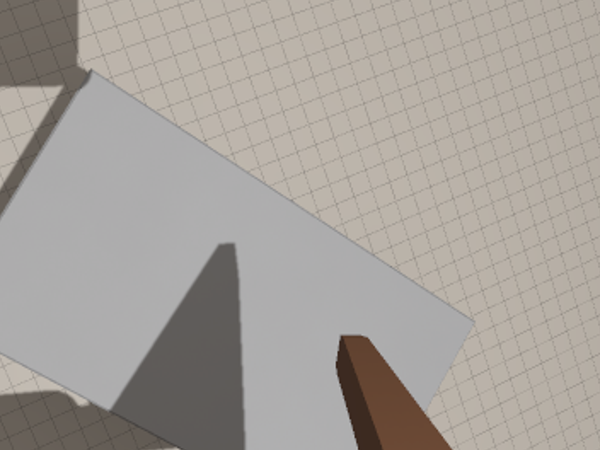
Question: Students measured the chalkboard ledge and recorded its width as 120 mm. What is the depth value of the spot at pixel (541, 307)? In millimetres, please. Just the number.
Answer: 284

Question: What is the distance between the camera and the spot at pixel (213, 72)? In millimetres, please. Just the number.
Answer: 226

